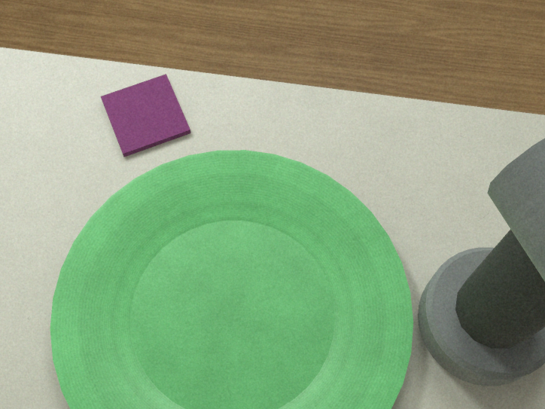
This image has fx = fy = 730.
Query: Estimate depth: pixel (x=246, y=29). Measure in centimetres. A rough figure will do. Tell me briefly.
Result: Looks like 145 cm.
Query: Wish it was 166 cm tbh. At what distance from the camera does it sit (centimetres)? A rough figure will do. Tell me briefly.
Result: Looks like 145 cm.
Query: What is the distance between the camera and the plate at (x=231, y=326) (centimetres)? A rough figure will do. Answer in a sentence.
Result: The camera is 54 cm from the plate at (x=231, y=326).
